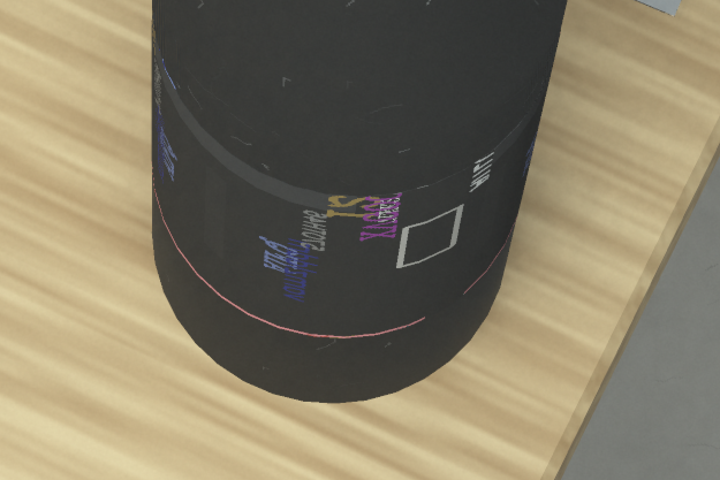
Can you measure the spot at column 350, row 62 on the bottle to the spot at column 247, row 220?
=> 6.8 cm
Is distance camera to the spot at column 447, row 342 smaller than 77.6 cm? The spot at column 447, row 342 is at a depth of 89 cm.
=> no
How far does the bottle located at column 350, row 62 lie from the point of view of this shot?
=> 74.7 cm
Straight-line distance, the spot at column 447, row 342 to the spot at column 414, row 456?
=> 2.3 cm
